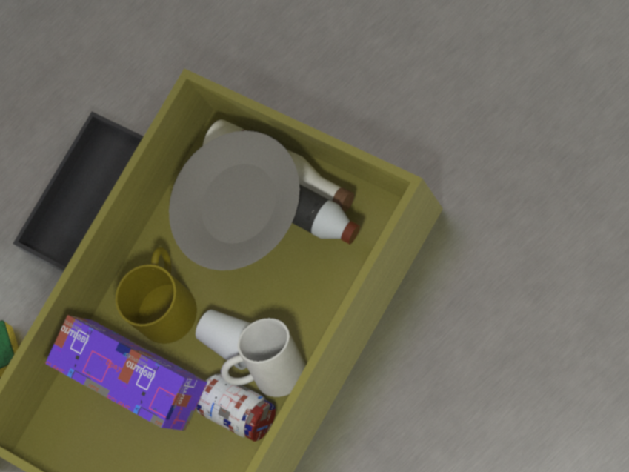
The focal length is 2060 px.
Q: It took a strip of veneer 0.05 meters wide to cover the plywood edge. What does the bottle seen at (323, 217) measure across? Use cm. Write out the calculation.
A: Distance ≈ 282.7 cm
Edge pixels: (315, 234), (332, 201)
Span in pixels = √((332 − 315)² + (234 − 201)²) = 37 px
True span = distance × span in pixels ÷ focal length = 282.7 × 37 ÷ 2060 = 5.1 cm
